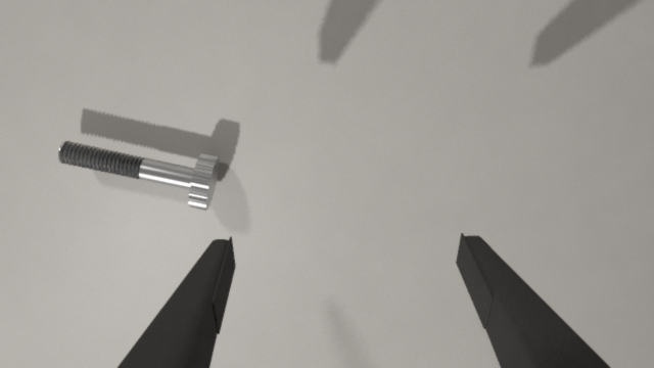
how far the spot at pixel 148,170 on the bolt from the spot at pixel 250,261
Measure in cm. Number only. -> 8.7
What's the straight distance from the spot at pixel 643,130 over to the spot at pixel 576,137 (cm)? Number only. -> 3.4
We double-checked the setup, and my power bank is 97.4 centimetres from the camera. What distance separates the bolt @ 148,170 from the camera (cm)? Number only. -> 22.2
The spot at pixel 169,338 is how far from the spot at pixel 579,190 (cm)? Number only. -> 23
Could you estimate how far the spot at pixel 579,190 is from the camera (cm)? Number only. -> 25.1
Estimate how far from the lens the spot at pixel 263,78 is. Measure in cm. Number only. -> 21.9
